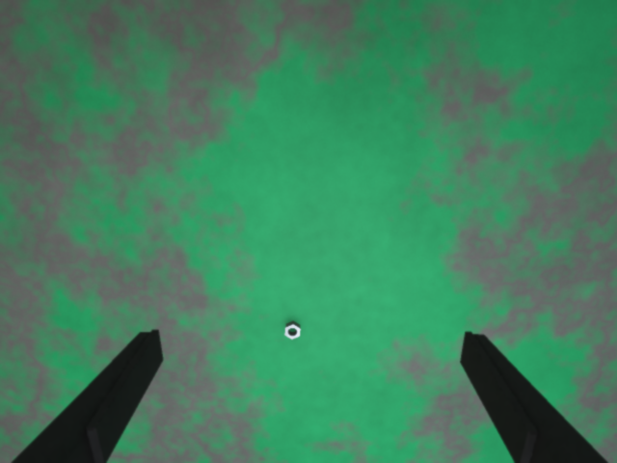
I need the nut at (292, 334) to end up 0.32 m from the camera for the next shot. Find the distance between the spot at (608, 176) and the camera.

That's 0.23 m.

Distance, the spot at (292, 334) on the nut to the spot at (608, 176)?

0.22 m or so.

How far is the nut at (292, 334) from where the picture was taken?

Somewhere near 0.26 m.

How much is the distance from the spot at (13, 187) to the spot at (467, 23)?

Approximately 0.27 m.

